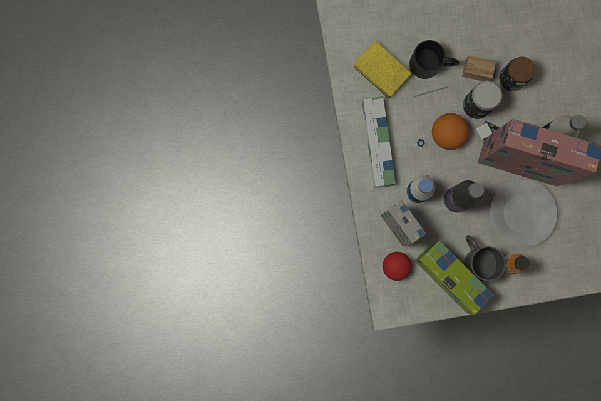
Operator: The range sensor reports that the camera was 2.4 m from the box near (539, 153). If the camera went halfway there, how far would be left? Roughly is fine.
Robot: Going by the figure you gave, it's 1.2 m.
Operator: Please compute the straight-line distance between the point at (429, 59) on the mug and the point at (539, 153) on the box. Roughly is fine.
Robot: The vector from the point at (429, 59) on the mug to the point at (539, 153) on the box has a length of 0.5 m.
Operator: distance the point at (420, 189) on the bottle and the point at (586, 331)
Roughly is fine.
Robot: The vector from the point at (420, 189) on the bottle to the point at (586, 331) has a length of 1.5 m.
